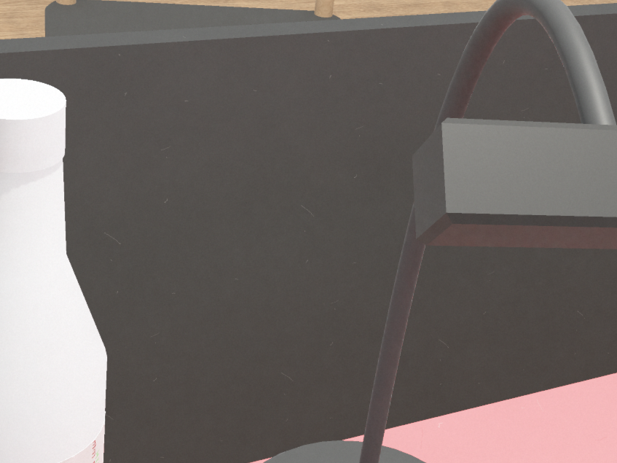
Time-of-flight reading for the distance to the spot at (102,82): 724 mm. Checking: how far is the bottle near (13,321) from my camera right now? 386 mm
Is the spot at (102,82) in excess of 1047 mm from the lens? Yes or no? No
